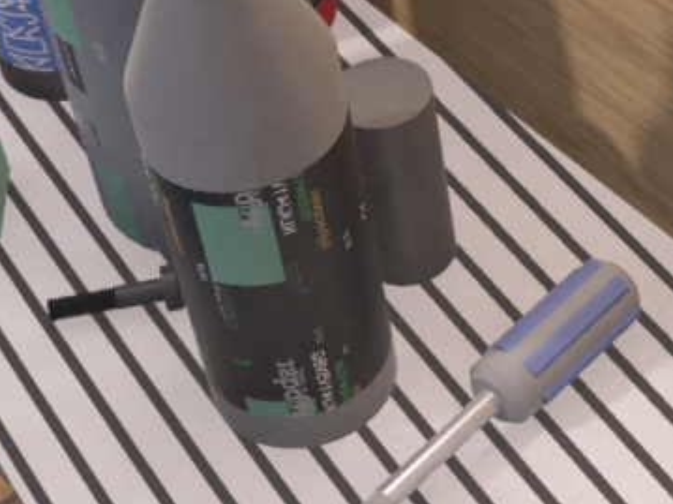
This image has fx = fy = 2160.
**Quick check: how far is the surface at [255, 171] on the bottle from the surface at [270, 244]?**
28 mm

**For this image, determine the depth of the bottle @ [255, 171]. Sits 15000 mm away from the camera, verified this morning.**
I think there's been a mix-up: it looks like 569 mm, not 15000 mm.

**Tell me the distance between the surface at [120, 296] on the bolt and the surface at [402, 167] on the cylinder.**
105 mm

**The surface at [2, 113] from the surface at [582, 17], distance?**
229 mm

